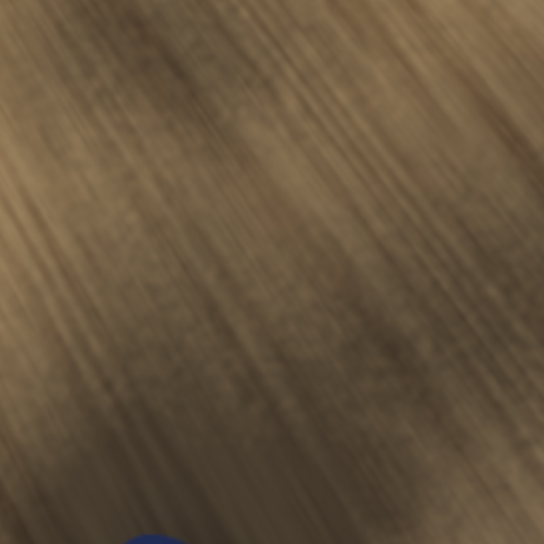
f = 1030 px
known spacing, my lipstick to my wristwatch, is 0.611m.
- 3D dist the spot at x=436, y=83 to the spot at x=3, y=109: 0.096m
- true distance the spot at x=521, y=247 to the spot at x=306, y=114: 0.053m
